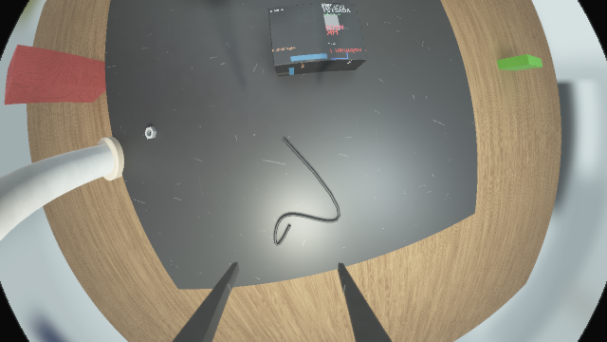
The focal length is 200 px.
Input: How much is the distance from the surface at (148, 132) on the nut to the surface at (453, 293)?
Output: approx. 297.5cm
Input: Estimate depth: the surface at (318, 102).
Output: approx. 28.8cm
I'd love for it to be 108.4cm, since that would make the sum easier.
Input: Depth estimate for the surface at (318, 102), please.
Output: approx. 28.8cm
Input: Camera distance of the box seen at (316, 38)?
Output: approx. 21.5cm
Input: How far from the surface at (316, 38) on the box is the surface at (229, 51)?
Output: approx. 14.2cm
